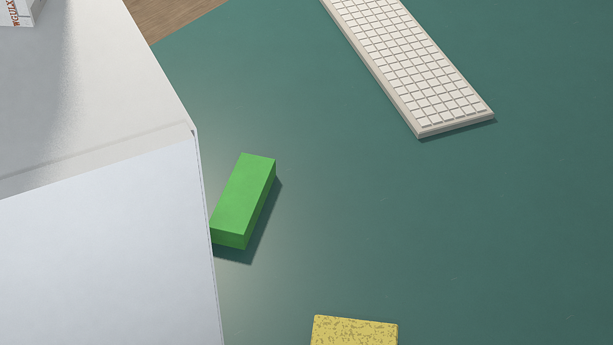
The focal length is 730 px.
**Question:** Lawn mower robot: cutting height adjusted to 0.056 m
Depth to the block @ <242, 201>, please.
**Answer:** About 0.963 m

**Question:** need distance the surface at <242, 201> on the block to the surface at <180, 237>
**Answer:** About 0.547 m

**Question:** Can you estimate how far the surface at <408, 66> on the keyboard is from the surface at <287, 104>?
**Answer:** About 0.21 m

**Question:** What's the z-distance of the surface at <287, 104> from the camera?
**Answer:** About 1.143 m

